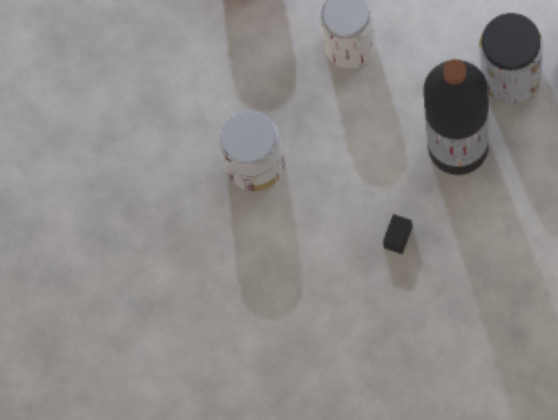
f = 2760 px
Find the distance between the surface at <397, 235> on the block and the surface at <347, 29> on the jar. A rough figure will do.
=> Approximately 0.3 metres
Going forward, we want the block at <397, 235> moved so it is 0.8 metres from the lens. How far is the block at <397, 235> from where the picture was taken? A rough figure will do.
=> Approximately 3.9 metres
